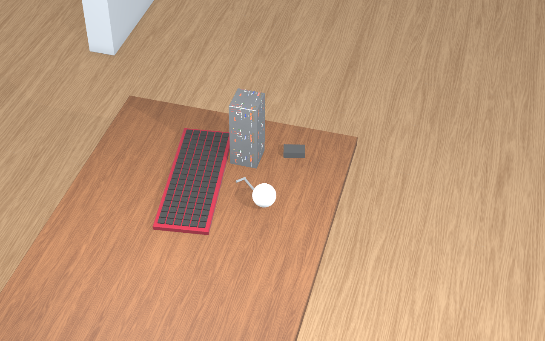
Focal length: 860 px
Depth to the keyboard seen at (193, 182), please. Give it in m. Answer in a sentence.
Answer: The camera sees the keyboard seen at (193, 182) at a depth of 2.07 m.
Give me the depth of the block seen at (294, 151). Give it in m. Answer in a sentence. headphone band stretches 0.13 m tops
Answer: The distance between the lens and the block seen at (294, 151) is 2.17 m.
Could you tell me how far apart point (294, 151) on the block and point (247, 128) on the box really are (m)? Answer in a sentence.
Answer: The direct distance between point (294, 151) on the block and point (247, 128) on the box works out to 0.17 m.
